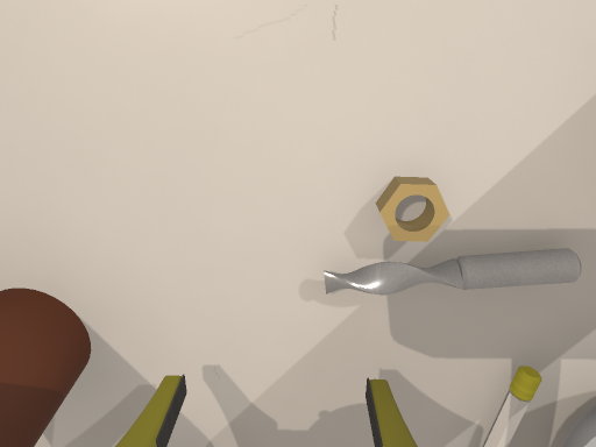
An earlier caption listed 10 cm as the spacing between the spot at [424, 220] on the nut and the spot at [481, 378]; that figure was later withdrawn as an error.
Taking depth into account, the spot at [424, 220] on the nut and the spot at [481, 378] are 7.8 cm apart.
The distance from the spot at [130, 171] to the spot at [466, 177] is 11.4 cm.
